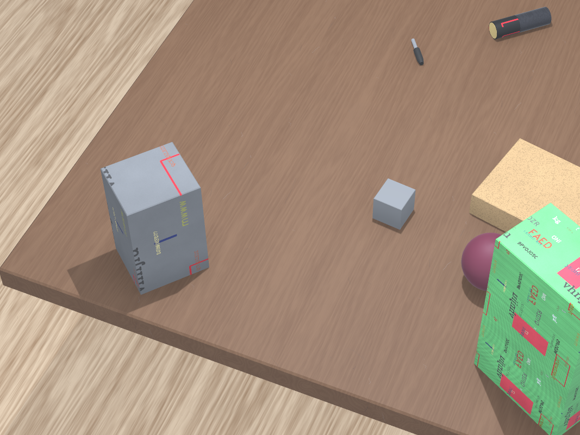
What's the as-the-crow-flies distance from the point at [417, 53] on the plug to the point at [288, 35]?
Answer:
Somewhere around 15.3 centimetres.
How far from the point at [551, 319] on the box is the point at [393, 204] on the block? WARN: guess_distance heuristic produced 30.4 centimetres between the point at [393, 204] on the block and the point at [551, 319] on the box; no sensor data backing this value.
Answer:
Around 27.7 centimetres.
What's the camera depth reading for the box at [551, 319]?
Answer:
It's about 102.5 centimetres away.
